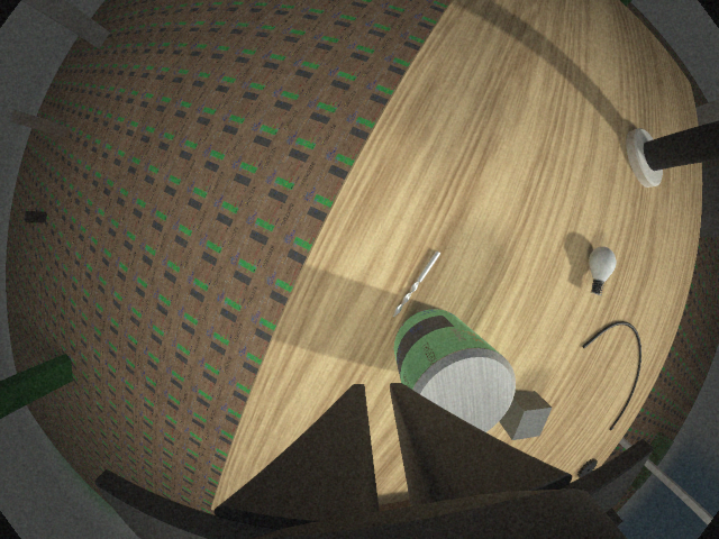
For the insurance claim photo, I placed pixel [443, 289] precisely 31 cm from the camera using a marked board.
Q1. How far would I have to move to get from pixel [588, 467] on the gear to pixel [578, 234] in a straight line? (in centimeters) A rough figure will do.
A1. 53 cm

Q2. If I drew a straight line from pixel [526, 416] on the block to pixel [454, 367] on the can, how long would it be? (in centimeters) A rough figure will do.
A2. 22 cm

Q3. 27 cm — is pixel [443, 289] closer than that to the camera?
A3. Nope

